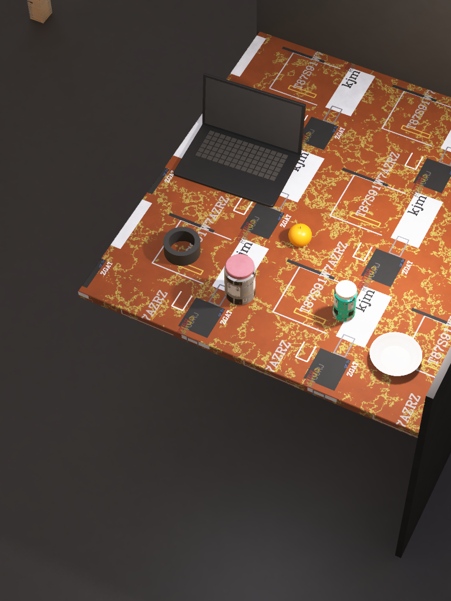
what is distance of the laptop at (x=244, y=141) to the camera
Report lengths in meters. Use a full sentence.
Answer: In camera coordinates, the laptop at (x=244, y=141) has a depth of 4.35 meters.
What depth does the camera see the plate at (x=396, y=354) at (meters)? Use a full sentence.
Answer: The distance from the camera to the plate at (x=396, y=354) is 3.89 meters.
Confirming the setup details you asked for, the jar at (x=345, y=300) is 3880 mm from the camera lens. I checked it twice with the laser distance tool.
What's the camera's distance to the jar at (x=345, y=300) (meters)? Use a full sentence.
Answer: The camera is separated from the jar at (x=345, y=300) by 3.88 meters.
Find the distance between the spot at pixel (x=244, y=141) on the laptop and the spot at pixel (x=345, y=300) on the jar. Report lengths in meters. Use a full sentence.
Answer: The direct distance between the spot at pixel (x=244, y=141) on the laptop and the spot at pixel (x=345, y=300) on the jar works out to 0.73 meters.
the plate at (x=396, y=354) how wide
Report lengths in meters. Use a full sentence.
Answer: Width-wise, the plate at (x=396, y=354) comes in at 0.14 meters.
